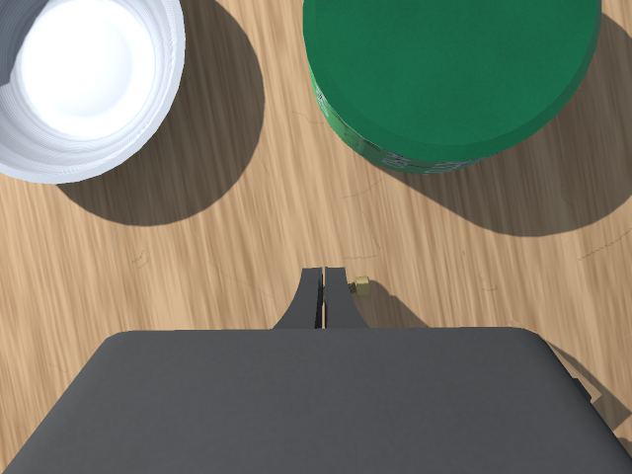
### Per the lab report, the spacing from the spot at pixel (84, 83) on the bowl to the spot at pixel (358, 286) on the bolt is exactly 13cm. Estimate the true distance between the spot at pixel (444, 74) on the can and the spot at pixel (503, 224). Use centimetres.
Straight line: 6.3cm.

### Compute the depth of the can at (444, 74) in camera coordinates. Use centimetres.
The depth is 10.3cm.

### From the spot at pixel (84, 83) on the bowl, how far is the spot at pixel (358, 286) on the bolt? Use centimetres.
It comes to 13cm.

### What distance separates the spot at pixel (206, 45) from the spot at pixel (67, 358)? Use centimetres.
Straight line: 13.7cm.

